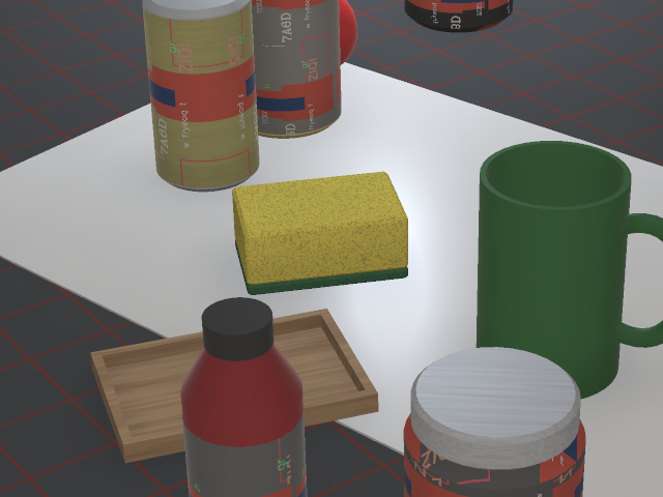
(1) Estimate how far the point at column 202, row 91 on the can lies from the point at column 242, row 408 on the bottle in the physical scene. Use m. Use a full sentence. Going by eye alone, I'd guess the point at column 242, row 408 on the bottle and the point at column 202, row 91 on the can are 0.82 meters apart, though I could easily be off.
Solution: The point at column 242, row 408 on the bottle and the point at column 202, row 91 on the can are 0.362 meters apart.
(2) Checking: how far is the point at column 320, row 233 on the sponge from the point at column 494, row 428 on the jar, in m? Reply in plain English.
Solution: Straight-line distance, the point at column 320, row 233 on the sponge to the point at column 494, row 428 on the jar: 0.34 meters.
